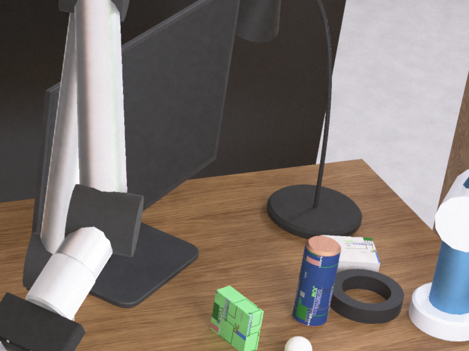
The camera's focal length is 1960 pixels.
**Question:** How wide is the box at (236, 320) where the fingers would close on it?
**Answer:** 0.08 meters

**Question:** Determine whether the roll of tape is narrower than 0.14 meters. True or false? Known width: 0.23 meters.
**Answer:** false

